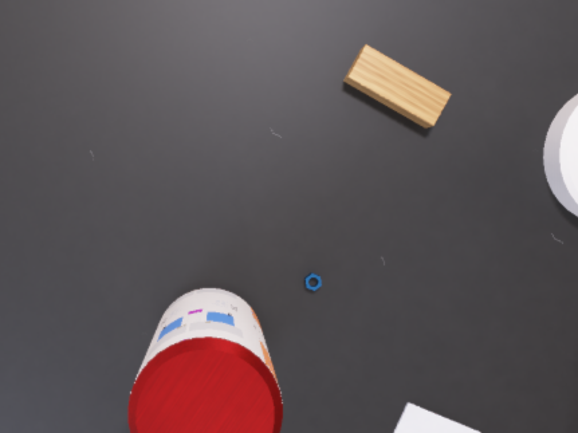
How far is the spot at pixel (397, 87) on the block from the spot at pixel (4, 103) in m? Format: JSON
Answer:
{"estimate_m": 0.238}
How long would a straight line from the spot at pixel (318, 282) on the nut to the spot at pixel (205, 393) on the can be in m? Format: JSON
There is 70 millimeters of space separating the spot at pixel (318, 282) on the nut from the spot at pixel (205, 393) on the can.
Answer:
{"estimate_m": 0.07}
